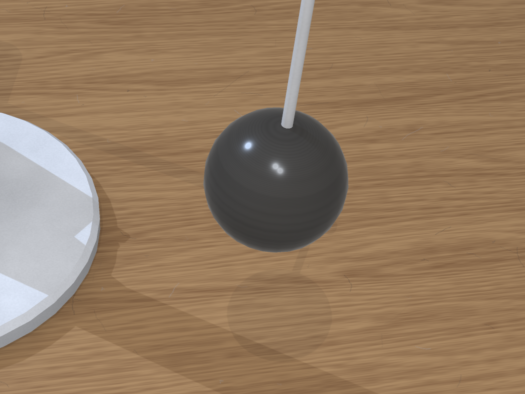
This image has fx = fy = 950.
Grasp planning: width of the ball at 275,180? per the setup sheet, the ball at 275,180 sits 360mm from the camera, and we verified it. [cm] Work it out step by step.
Depth ≈ 36.0 cm, as given
Opposite edges: (203, 179), (347, 179)
Size in the image = 347 − 203 = 144 px
Physical size = depth × size in the image / focal length = 36.0 × 144 / 950 = 5.5 cm
